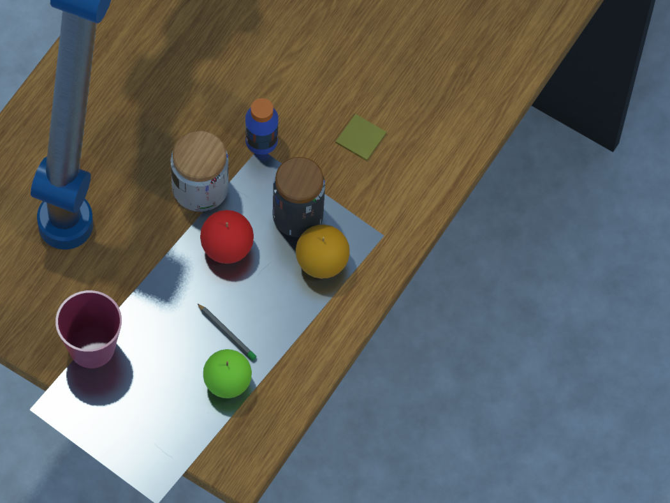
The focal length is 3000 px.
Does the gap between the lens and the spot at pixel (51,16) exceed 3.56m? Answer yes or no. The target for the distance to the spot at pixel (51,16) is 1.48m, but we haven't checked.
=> Yes.
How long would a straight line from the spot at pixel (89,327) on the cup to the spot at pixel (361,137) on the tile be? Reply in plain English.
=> Roughly 0.46m.
